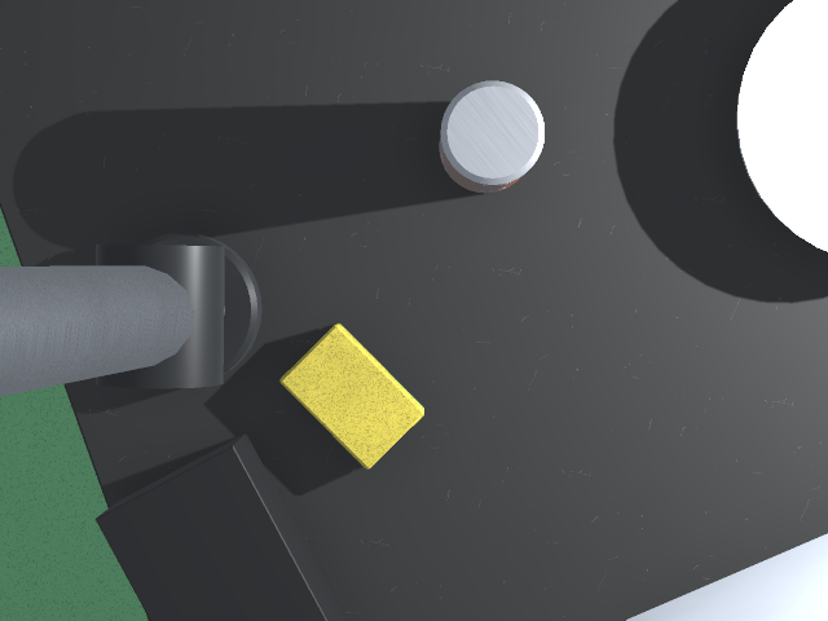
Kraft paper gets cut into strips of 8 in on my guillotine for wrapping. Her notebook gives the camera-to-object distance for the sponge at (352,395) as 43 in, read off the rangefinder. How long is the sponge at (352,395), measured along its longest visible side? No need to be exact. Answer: 4 in.
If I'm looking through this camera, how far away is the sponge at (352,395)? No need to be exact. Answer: 43 in.
